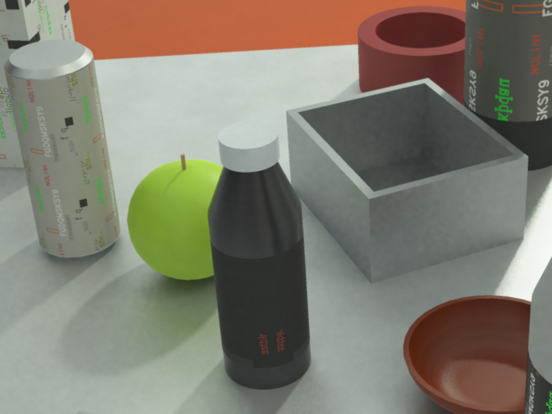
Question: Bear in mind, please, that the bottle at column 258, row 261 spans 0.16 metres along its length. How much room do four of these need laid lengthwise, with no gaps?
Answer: 0.64 metres.

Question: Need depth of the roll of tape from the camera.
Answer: 0.935 metres.

